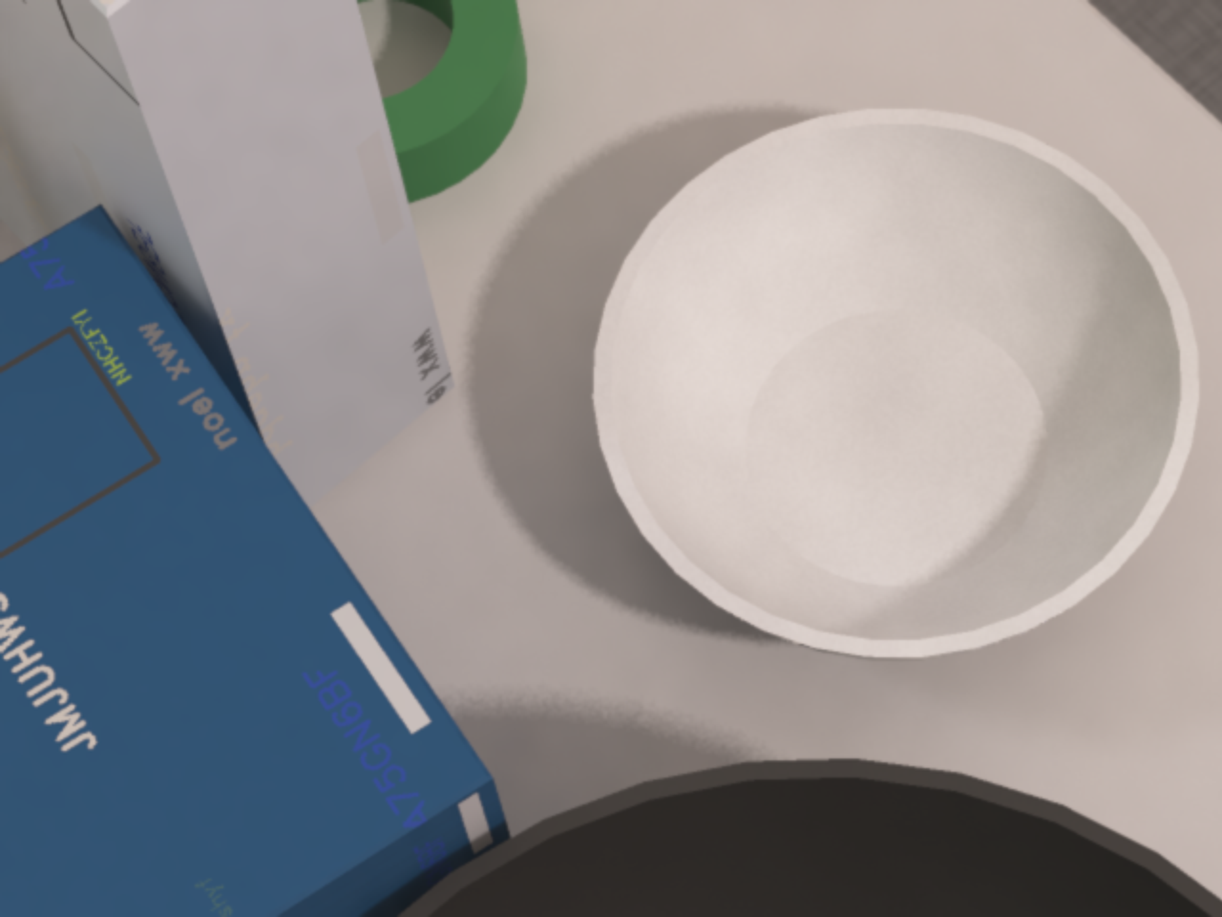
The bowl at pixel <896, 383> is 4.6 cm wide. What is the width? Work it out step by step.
Real size ≈ 4.6 cm, as given
There's nothing to calculate: the width is 4.6 cm.
